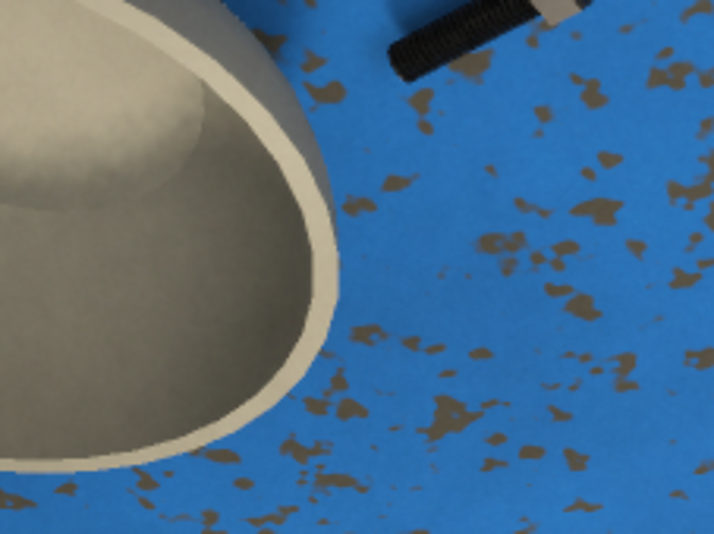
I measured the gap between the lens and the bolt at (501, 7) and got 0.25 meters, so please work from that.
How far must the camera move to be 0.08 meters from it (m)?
It works out to 0.17 meters.

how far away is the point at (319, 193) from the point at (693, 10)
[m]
0.077 meters

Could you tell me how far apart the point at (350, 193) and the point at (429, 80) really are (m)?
Straight line: 0.034 meters.

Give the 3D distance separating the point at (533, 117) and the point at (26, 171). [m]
I get 0.097 meters.

